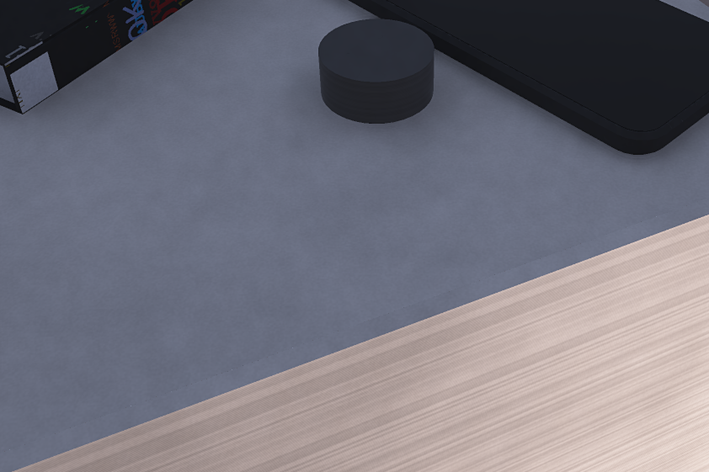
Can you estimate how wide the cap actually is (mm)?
33 mm
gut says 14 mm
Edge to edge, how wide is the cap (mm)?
33 mm
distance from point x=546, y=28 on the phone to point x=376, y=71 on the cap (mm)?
65 mm
